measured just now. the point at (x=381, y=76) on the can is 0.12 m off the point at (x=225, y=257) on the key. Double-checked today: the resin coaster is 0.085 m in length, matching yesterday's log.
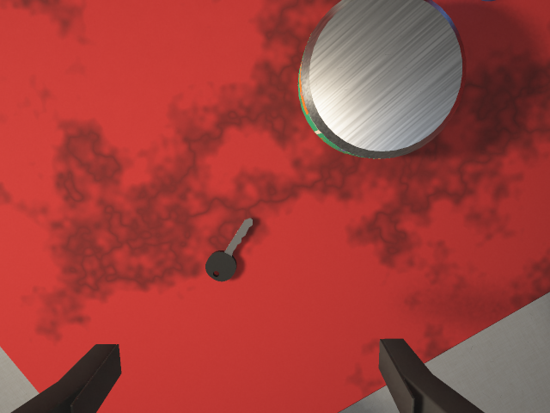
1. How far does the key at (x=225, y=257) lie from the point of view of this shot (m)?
0.203 m
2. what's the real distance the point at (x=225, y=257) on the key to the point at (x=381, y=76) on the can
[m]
0.12 m
